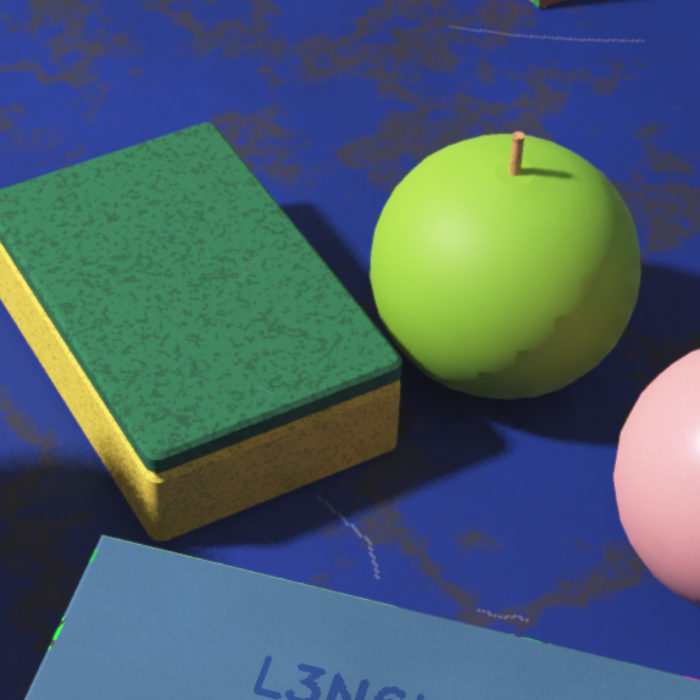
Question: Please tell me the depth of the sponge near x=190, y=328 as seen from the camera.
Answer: 45 cm

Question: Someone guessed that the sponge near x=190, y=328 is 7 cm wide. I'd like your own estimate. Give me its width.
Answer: 6 cm

